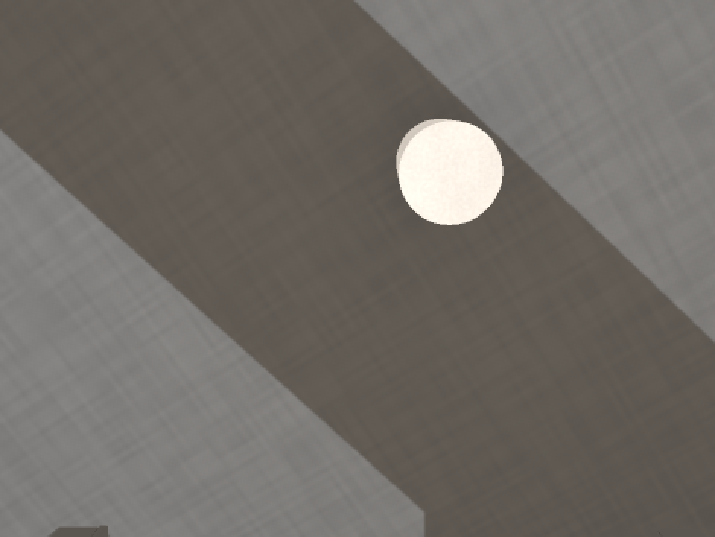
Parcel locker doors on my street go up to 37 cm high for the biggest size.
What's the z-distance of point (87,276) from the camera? About 18.1 cm.
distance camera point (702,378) About 18.1 cm.
